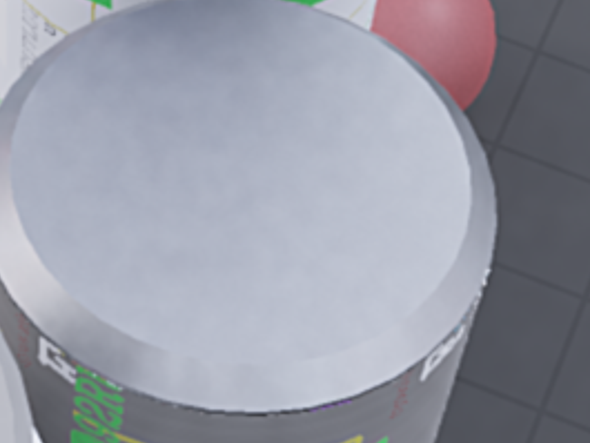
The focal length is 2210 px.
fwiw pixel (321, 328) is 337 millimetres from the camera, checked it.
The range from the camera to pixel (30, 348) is 345 millimetres.
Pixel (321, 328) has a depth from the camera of 337 millimetres.
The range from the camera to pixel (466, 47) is 527 millimetres.
